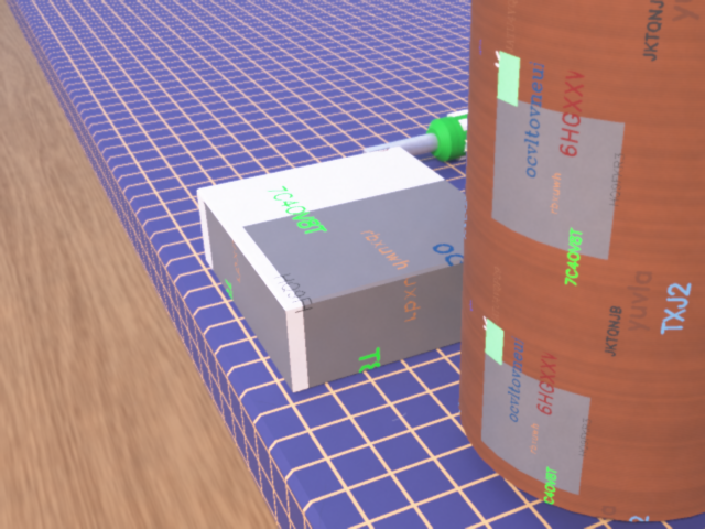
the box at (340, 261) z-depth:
9.5 in
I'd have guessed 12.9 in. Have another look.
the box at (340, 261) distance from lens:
9.5 in
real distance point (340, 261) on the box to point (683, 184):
4.4 in
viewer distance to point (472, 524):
7.6 in
